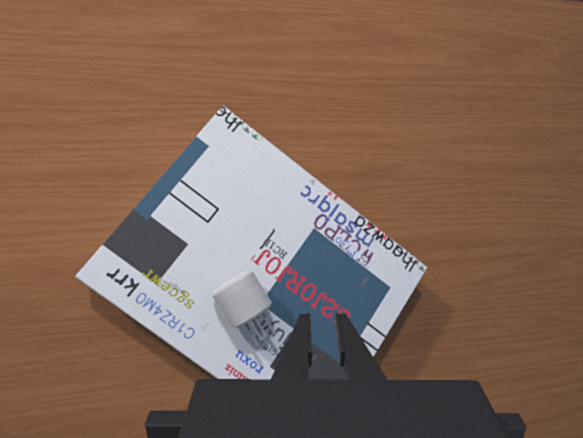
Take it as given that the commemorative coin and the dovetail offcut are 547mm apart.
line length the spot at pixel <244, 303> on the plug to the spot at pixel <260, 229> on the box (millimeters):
64
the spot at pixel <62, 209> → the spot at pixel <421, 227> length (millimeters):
290
